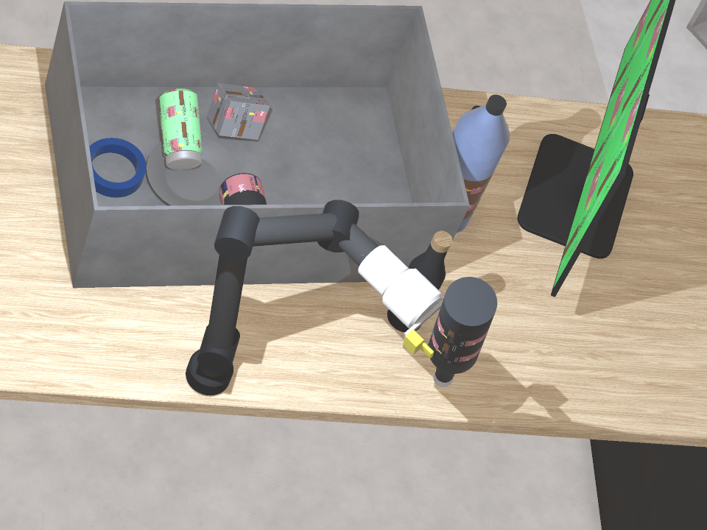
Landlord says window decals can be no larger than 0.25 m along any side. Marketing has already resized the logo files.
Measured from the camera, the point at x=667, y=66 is 5.63 m away.
